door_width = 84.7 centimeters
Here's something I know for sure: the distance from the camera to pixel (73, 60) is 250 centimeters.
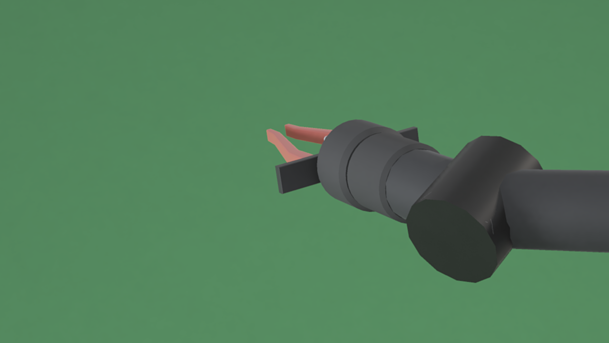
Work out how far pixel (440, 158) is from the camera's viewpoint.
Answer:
61.9 centimeters.
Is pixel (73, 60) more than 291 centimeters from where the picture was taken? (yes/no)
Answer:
No.
